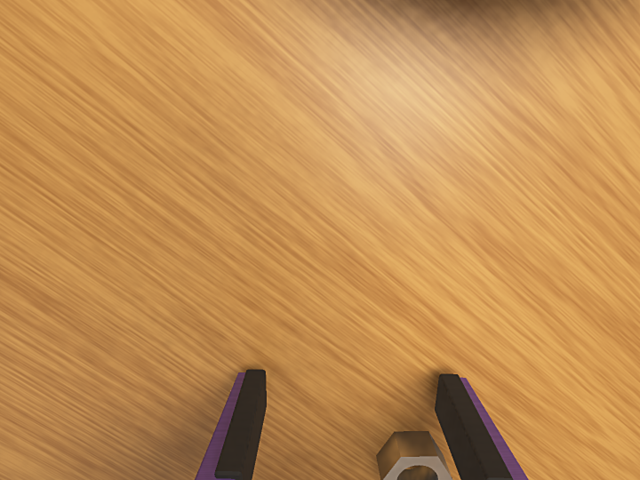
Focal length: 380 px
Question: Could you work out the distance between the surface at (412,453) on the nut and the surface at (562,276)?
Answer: about 6.8 cm

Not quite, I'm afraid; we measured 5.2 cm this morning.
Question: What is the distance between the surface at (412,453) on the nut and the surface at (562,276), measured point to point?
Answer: 5.2 cm

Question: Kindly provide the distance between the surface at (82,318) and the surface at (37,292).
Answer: about 1.1 cm

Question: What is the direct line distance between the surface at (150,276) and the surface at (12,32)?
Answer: about 5 cm

